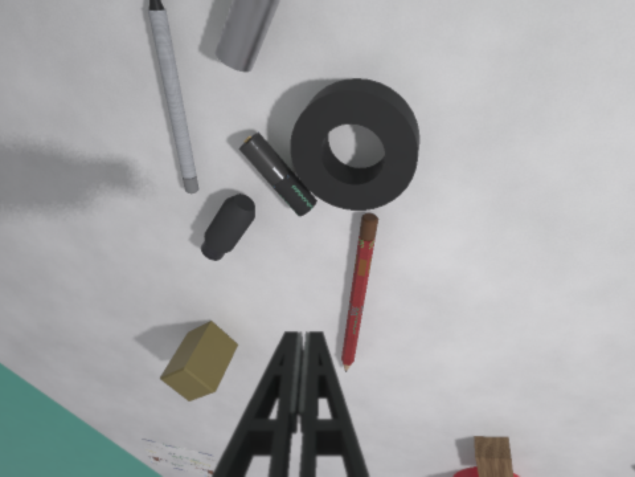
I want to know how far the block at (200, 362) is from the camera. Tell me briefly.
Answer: In camera coordinates, the block at (200, 362) has a depth of 31.6cm.
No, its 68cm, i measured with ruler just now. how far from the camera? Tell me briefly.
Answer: The z-distance from the camera to the block at (200, 362) is 68cm.
